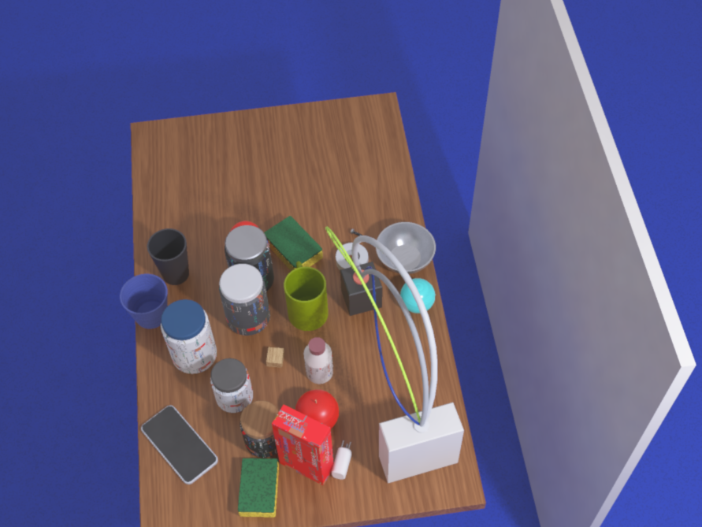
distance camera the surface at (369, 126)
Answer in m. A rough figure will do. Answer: 2.2 metres
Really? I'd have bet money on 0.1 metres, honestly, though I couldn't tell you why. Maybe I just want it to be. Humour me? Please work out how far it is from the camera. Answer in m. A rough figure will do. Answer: 2.2 metres
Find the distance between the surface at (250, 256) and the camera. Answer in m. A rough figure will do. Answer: 1.8 metres
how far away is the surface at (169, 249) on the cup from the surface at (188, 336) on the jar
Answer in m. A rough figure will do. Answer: 0.3 metres
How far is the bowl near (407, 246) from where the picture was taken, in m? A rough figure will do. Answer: 2 metres
